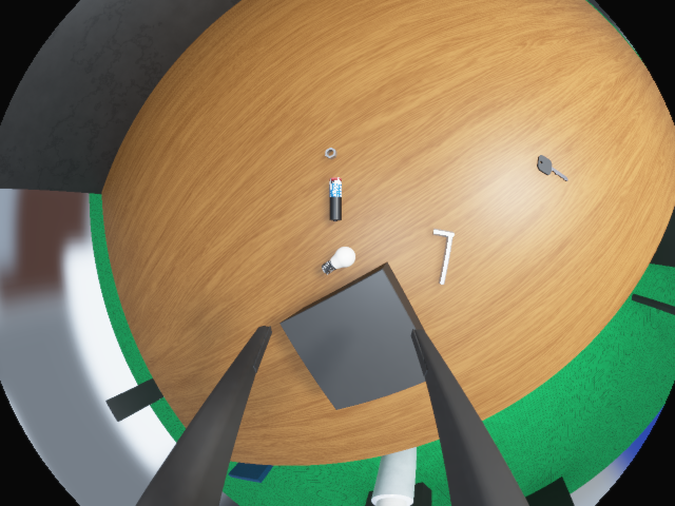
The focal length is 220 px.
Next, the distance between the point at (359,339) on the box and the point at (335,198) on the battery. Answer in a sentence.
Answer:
The segment joining the point at (359,339) on the box and the point at (335,198) on the battery has a length of 15.4 centimeters.
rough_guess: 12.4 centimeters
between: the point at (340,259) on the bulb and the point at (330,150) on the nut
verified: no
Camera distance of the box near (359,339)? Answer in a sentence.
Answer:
The distance from the camera to the box near (359,339) is 20.1 centimeters.
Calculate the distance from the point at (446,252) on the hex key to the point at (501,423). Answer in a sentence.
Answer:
The Euclidean distance from the point at (446,252) on the hex key to the point at (501,423) measures 157.7 centimeters.
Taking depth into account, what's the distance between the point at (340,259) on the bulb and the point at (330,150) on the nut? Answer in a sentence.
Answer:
Measured point to point, the point at (340,259) on the bulb and the point at (330,150) on the nut are 13.6 centimeters apart.
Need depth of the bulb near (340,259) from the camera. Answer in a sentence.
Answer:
Relative to the camera, the bulb near (340,259) sits at a depth of 24.4 centimeters.
